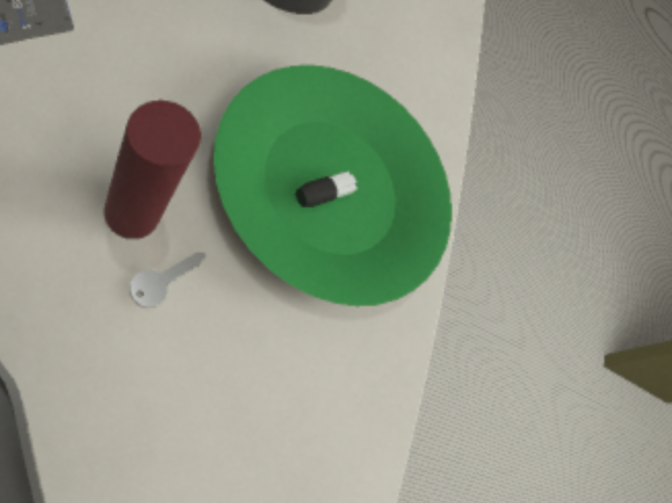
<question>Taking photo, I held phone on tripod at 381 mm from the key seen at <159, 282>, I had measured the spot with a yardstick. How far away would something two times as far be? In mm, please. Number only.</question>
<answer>762</answer>
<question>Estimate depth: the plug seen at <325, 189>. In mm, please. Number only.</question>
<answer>441</answer>
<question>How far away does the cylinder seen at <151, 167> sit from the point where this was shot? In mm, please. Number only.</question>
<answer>291</answer>
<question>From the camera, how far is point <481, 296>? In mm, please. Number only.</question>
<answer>1725</answer>
